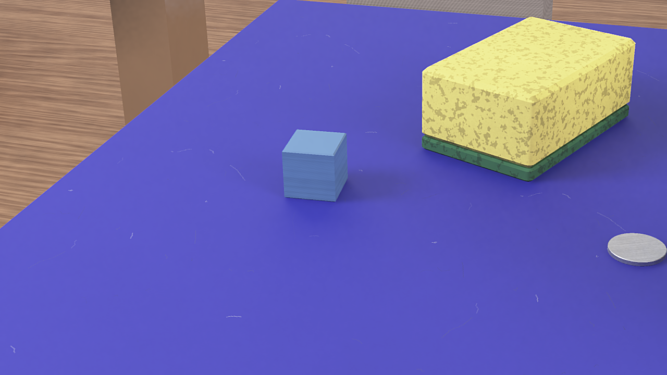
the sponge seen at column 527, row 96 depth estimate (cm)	44.9
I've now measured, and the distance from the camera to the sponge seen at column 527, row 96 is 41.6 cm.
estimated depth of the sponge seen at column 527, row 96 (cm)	41.6
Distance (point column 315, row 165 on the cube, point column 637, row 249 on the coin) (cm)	11.9
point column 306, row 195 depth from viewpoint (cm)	42.1
